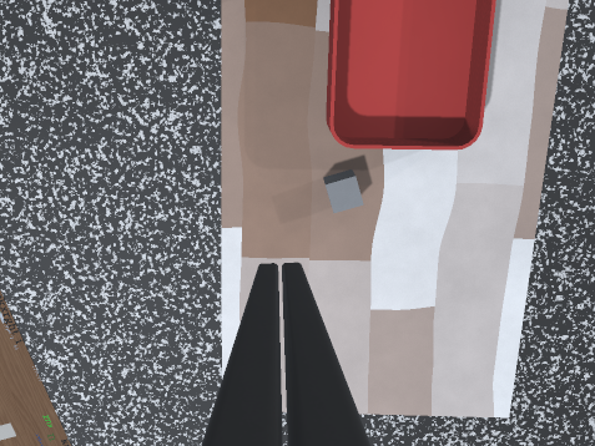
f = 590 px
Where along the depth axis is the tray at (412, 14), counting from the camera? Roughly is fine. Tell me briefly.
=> Estimated at 39 cm.
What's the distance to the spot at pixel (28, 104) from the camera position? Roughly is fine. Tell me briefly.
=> About 40 cm from the camera.
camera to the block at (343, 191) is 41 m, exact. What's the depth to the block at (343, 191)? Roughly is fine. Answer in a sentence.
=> About 41 cm, going by the photo. Is 41 m a typo?
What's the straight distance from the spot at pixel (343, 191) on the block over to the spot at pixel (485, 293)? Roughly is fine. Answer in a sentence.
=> The distance is about 14 cm.
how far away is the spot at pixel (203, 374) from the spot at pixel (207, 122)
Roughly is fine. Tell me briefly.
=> About 20 cm, straight-line.
